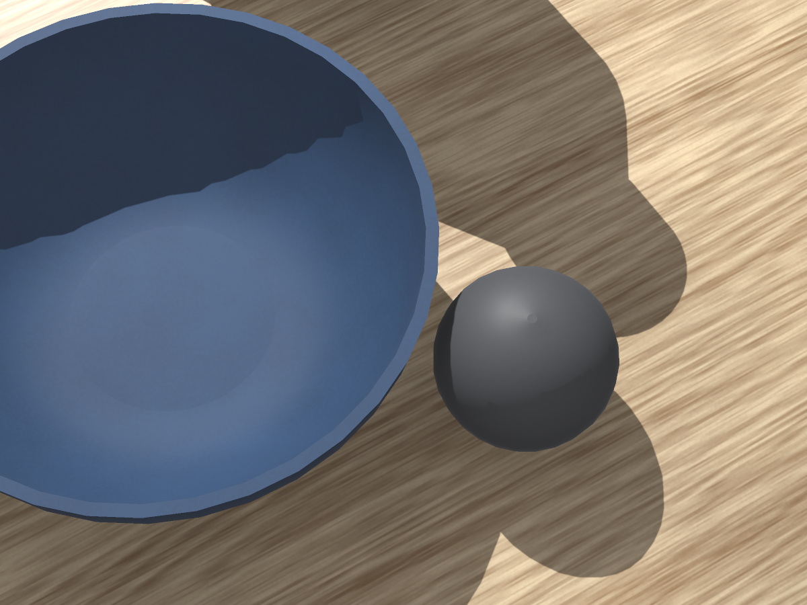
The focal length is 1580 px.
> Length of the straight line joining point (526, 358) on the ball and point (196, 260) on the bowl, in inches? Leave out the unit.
3.8
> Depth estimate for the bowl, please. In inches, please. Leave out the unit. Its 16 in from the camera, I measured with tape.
16
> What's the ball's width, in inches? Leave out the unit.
1.7
